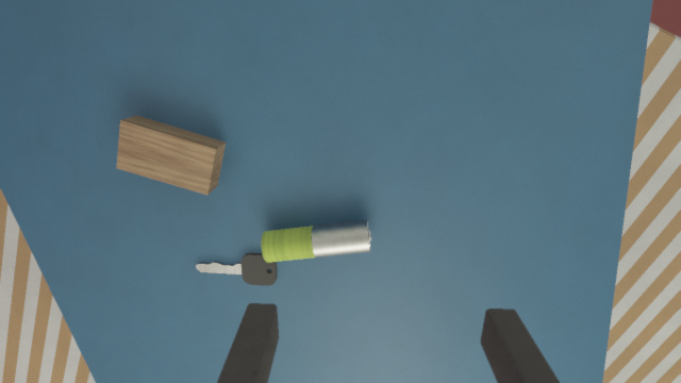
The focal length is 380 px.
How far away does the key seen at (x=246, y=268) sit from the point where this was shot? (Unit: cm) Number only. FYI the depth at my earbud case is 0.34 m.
27
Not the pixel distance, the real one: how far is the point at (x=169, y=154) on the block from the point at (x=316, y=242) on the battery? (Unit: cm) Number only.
10.4
